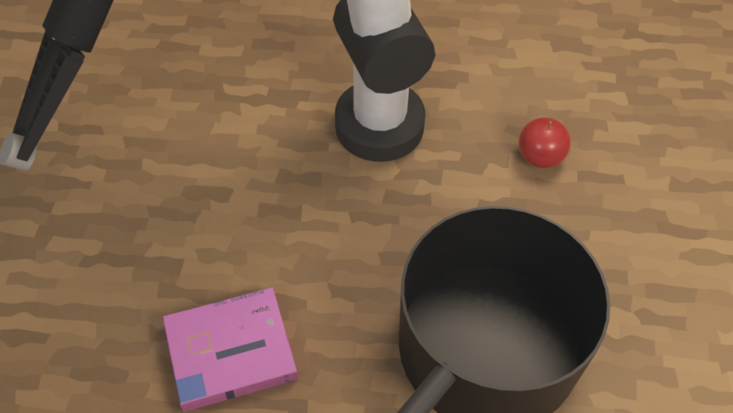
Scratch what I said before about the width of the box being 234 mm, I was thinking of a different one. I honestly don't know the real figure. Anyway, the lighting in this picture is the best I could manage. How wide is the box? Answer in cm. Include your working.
Distance from the camera ~ 87.3 cm
Edges: (172, 364), (285, 332)
Apparent span = sqrt((285 - 172)**2 + (364 - 332)**2) = 117 px
Focal length ~ 840 px
Actual span = distance from the camera * apparent span / focal length = 87.3 * 117 / 840 = 12.2 cm
